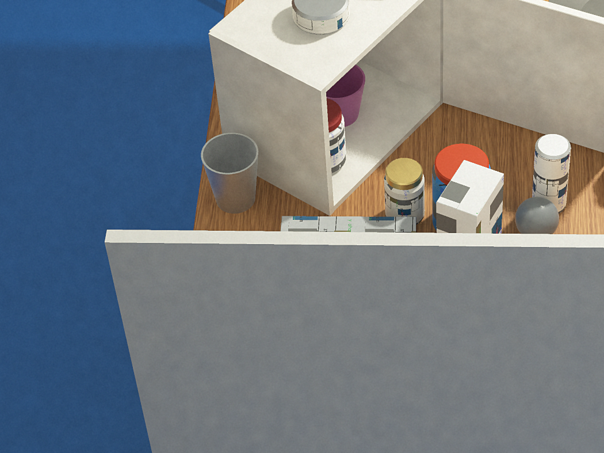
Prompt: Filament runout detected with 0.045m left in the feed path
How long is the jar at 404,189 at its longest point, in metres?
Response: 0.09m end to end.

